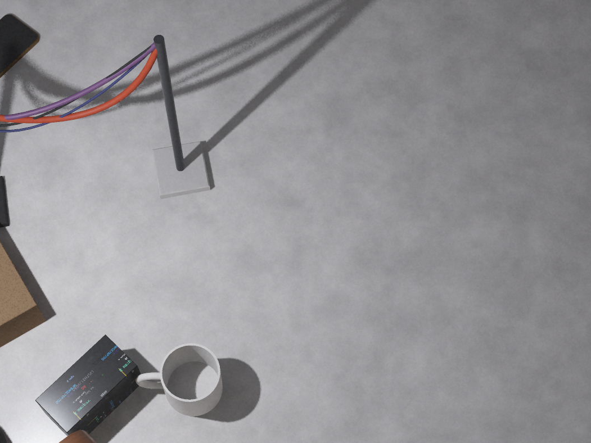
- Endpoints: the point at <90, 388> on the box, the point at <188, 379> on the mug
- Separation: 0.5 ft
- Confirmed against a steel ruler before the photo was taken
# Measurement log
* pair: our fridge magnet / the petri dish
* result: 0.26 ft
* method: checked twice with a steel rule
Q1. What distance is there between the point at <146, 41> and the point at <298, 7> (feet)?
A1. 0.9 ft

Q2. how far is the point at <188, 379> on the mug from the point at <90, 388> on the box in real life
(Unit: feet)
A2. 0.5 ft

